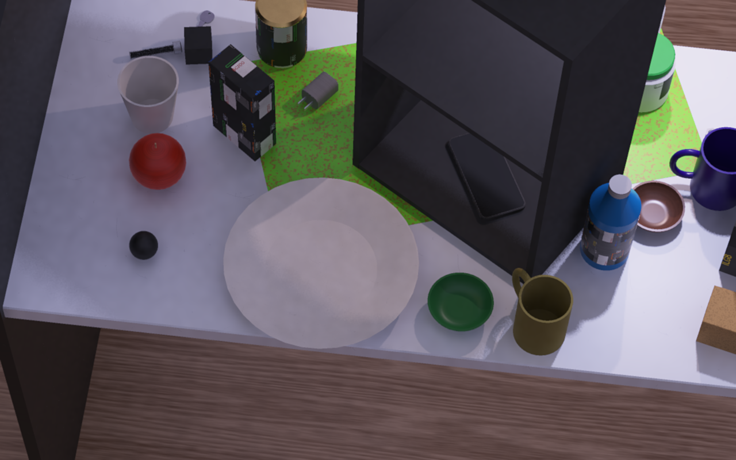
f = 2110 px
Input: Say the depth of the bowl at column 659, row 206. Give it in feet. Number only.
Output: 9.7
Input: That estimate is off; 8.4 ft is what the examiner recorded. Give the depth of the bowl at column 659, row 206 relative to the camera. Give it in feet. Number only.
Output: 8.4
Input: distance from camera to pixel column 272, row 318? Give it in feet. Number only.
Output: 8.1
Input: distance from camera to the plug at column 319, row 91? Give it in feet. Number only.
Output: 8.6
